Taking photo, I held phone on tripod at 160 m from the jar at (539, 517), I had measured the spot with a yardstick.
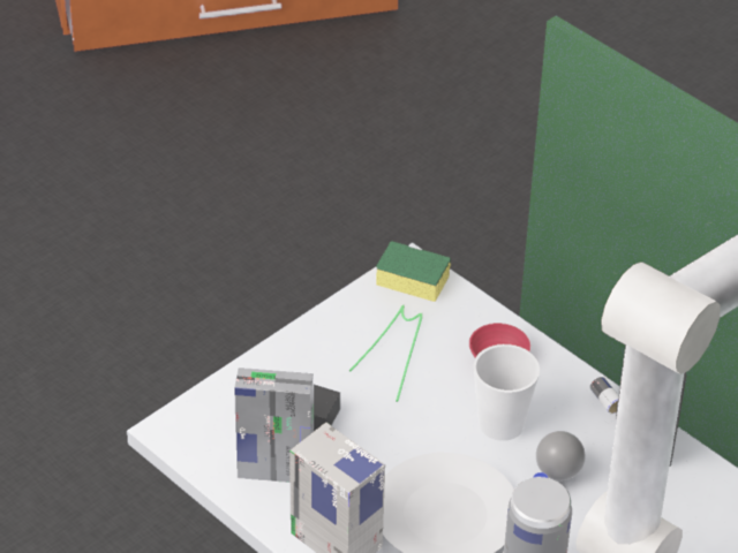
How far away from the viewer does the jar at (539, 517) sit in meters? I think there's been a mix-up: it looks like 2.72 m, not 160 m.
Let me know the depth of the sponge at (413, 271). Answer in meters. 3.2 m
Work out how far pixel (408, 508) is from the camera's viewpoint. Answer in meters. 2.92 m
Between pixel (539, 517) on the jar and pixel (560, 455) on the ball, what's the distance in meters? 0.22 m
